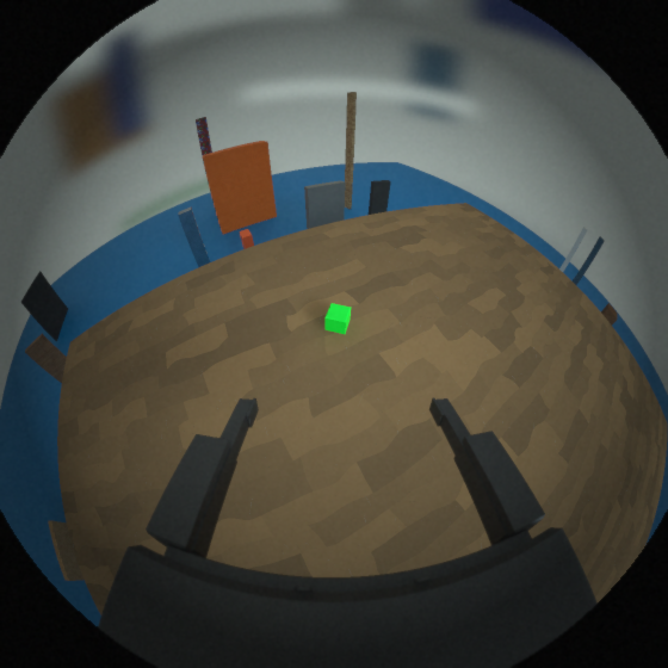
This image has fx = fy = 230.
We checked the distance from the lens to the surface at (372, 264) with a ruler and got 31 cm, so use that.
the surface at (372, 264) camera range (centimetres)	31
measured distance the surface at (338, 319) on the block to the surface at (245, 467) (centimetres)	16
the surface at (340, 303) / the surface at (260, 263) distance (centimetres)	14
